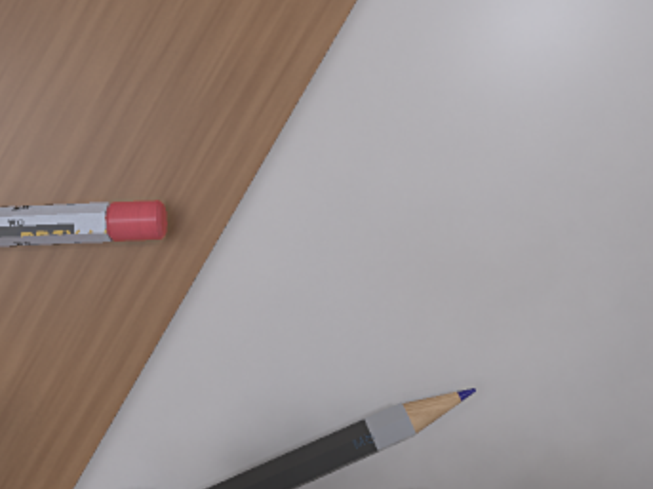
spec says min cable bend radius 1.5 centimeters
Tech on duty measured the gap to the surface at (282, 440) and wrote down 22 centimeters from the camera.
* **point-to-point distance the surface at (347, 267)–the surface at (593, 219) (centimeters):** 8
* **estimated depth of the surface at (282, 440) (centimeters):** 22
